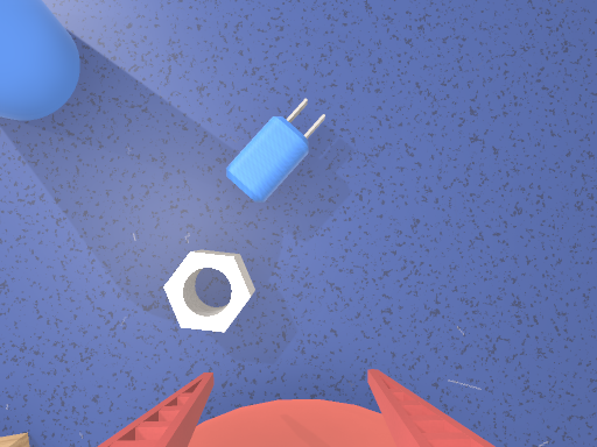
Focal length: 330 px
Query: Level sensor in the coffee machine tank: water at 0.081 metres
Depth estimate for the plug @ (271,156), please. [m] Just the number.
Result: 0.165
